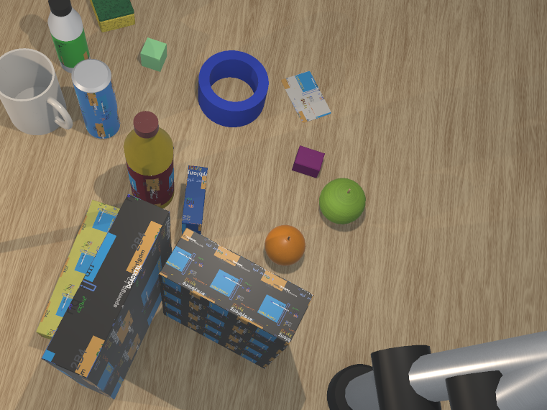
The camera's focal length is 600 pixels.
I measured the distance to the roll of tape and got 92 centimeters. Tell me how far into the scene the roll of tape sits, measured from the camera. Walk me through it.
Distance from the camera = 92.0 cm (from the question)
Answer: 92.0 cm
